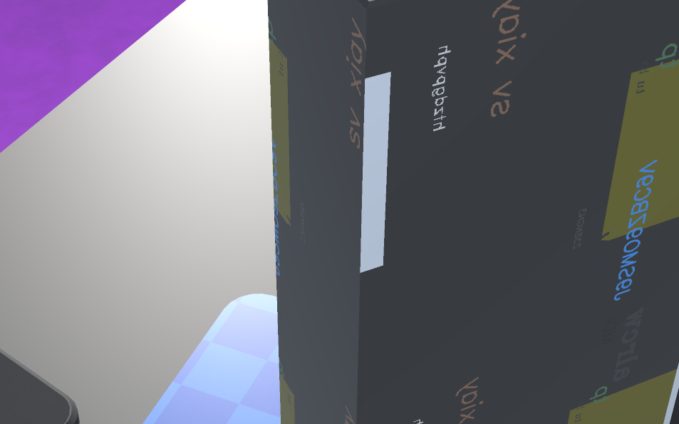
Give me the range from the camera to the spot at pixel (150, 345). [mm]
It's about 403 mm away.
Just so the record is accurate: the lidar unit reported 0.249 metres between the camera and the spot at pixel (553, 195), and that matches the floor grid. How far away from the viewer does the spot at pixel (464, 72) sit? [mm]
The camera is 219 mm from the spot at pixel (464, 72).
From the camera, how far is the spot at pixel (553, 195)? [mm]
It's 249 mm.
